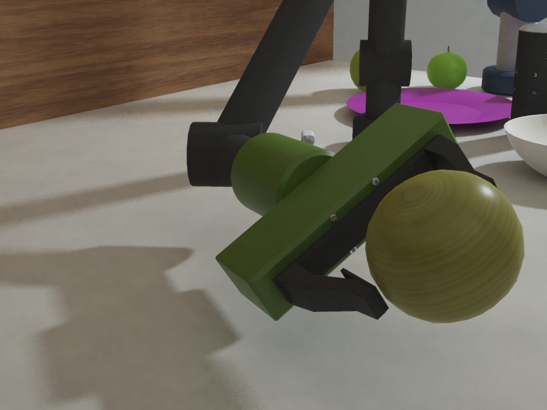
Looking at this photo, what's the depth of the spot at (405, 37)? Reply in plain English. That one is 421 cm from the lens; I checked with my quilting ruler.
The depth is 421 cm.
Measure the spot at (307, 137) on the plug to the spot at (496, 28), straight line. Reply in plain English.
322.1 cm
